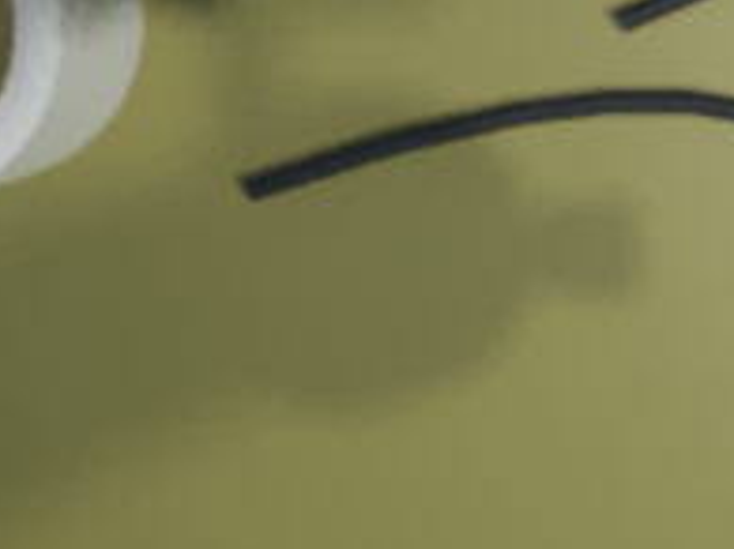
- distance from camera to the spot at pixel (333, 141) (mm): 361
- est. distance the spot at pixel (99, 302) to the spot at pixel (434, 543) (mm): 119
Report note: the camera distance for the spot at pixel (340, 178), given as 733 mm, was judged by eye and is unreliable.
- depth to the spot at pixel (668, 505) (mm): 365
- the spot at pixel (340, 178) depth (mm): 363
